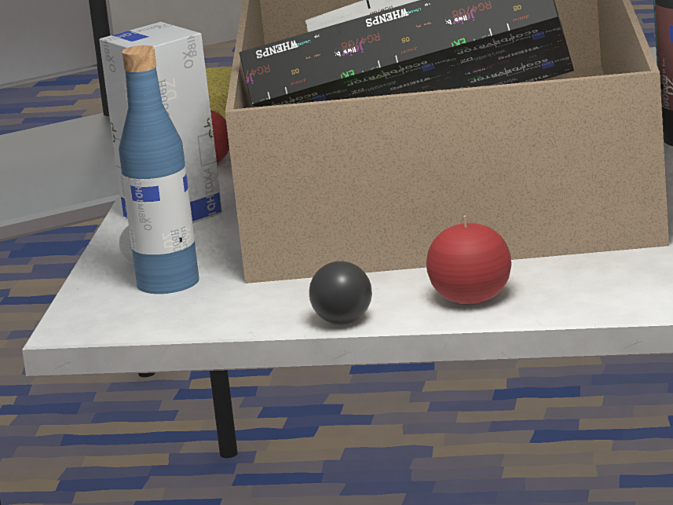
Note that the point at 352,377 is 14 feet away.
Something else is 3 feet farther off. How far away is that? 17 feet
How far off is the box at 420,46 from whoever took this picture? 8.1 feet
